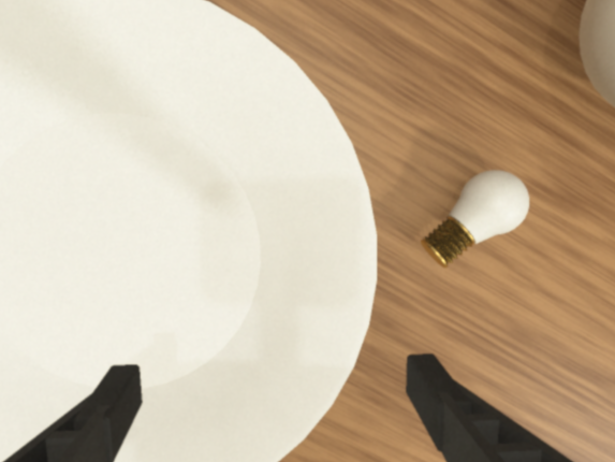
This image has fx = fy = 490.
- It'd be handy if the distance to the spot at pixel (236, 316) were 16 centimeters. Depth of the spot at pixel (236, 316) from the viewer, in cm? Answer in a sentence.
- It's about 18.4 centimeters away.
